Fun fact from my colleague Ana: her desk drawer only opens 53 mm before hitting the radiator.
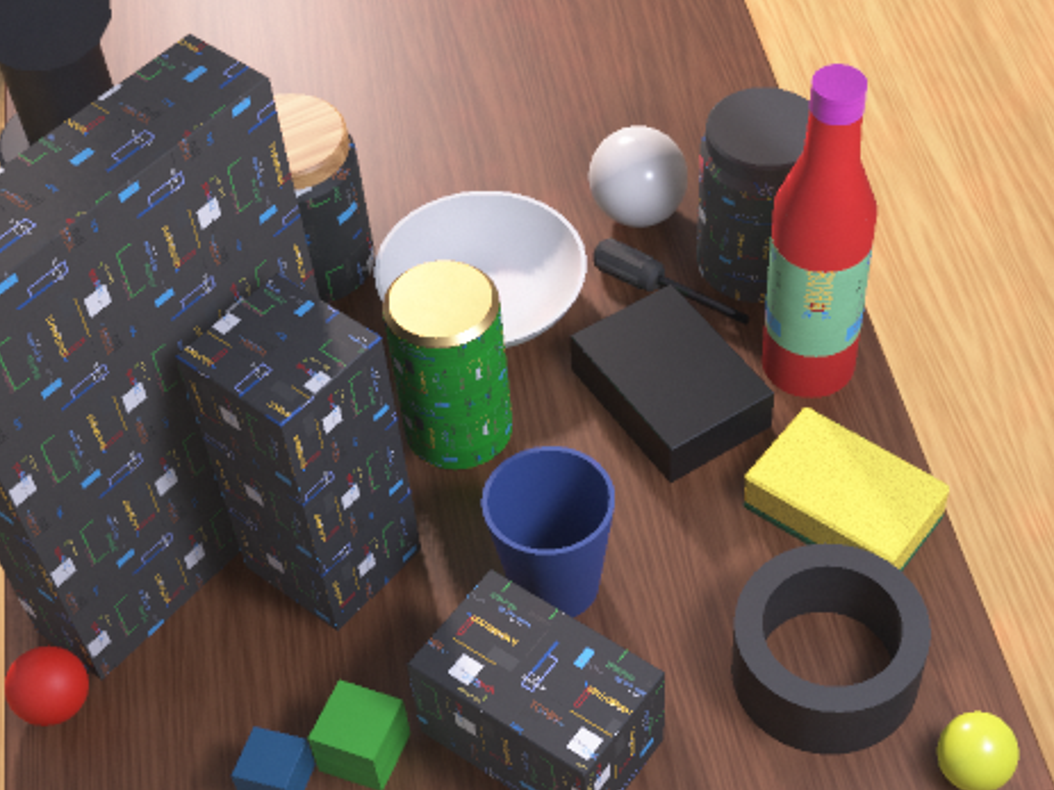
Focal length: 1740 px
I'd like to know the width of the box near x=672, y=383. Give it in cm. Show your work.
Depth ≈ 106.9 cm
Edge pixels: (614, 314), (730, 448)
Size in the image = √((730 - 614)² + (448 - 314)²) = 177 px
Real size = depth × size in the image / focal length = 106.9 × 177 / 1740 = 10.9 cm
